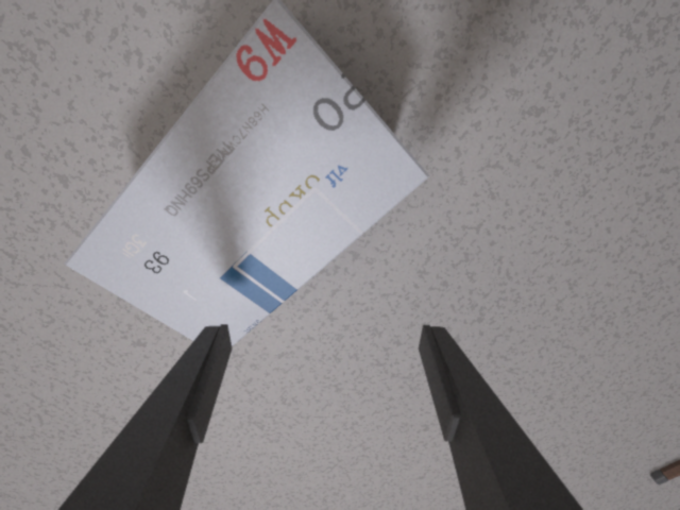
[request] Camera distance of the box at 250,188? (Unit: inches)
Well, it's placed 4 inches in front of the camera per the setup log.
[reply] 4
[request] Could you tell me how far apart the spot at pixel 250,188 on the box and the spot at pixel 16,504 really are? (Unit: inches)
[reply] 13.4
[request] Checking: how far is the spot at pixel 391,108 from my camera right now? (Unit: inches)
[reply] 5.7
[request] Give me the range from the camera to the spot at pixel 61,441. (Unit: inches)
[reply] 9.2
